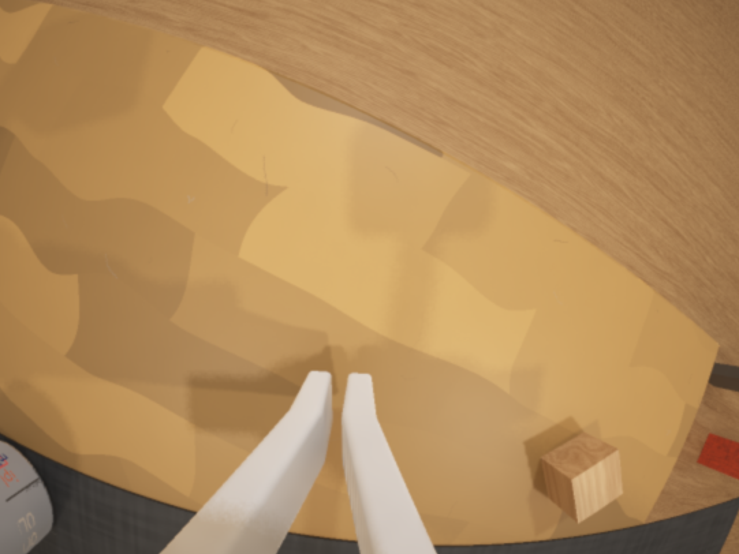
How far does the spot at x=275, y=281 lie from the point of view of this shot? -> 5 inches.
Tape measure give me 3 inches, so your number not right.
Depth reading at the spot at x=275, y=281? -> 3 inches.
